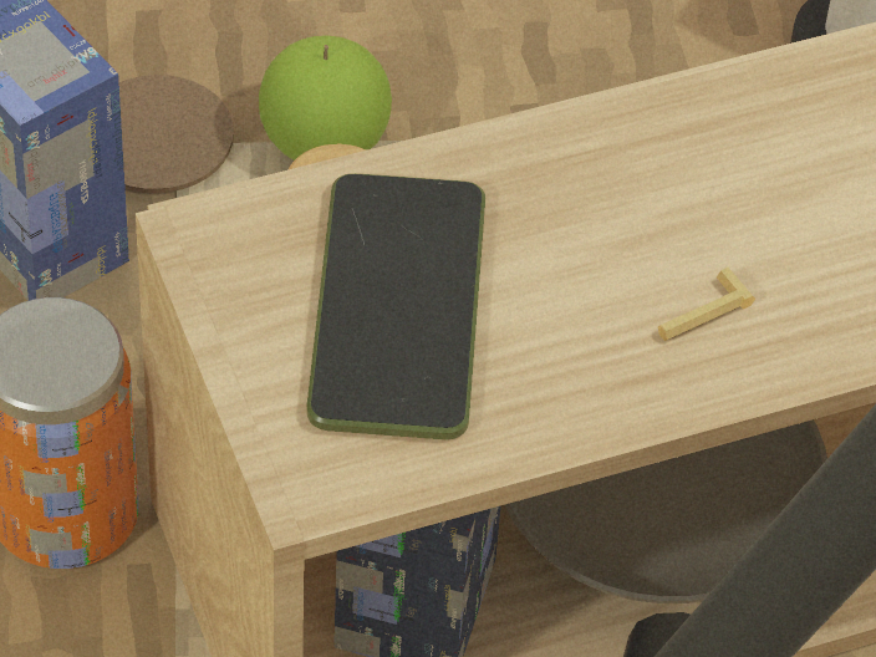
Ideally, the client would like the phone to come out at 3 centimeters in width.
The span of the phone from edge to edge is 8 centimeters.
